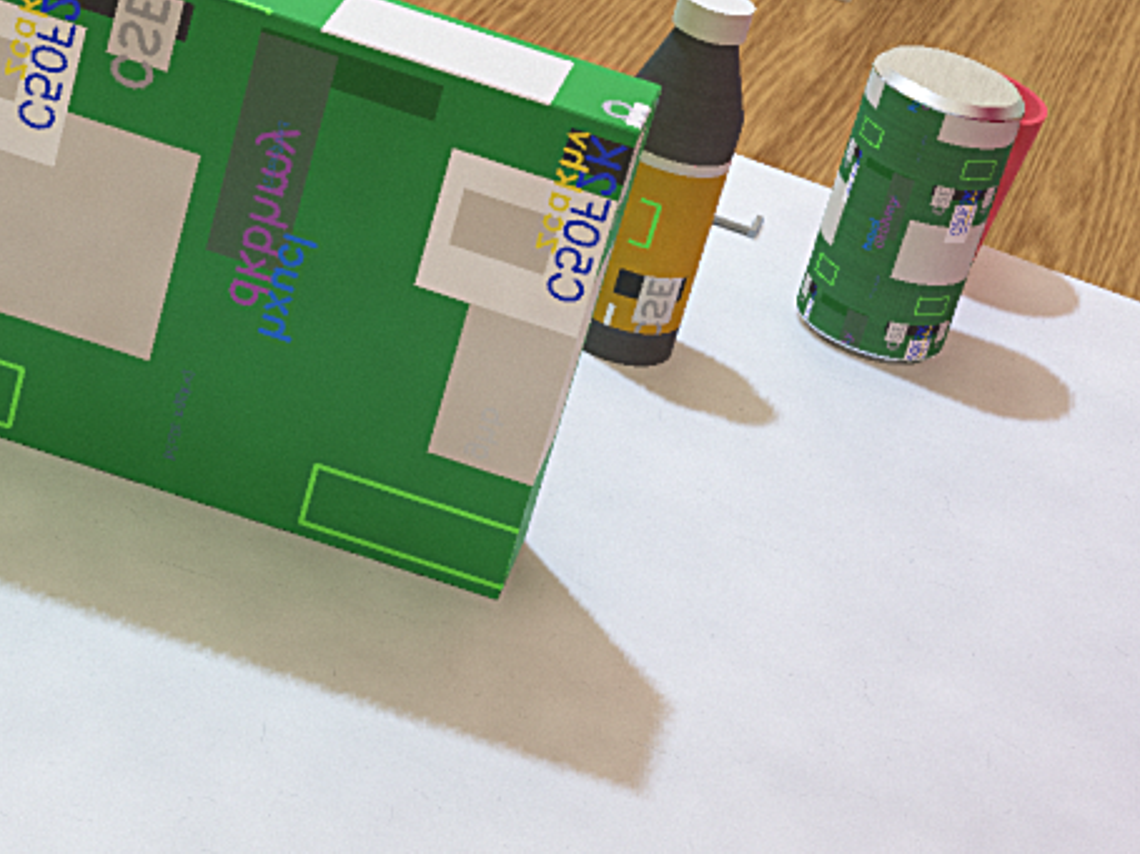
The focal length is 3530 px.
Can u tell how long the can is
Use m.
0.13
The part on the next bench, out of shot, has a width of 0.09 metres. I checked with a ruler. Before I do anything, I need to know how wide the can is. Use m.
0.06
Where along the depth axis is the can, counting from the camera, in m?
1.46
